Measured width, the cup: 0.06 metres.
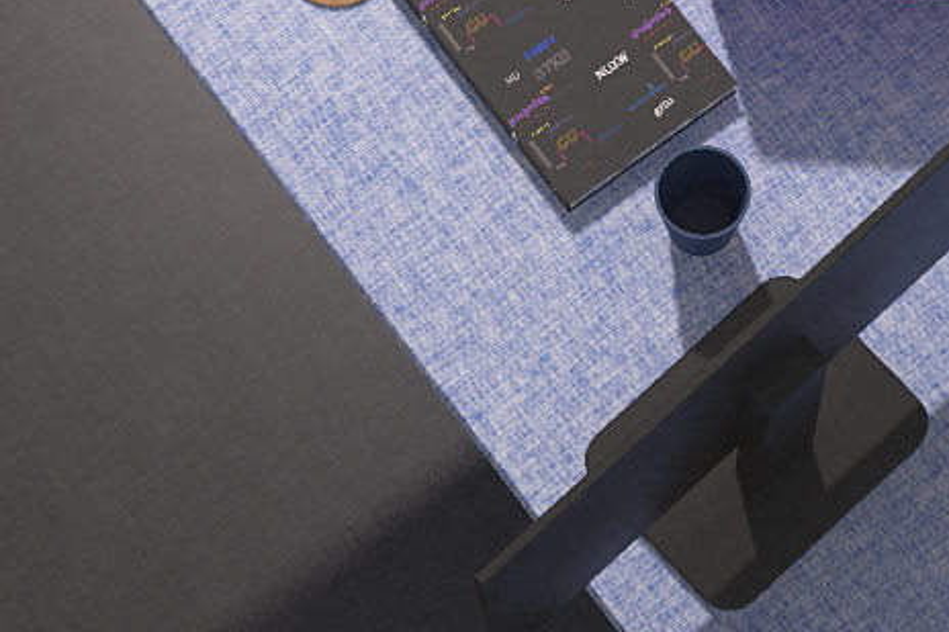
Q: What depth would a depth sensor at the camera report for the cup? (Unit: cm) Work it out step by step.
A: True size = 6.0 cm, as given
Edge pixels: (655, 200), (749, 200)
Apparent size = 749 - 655 = 94 px
Focal length ≈ 3920 px
Distance from the camera = focal length * true size / apparent size = 3920 * 6.0 / 94 = 250.2 cm
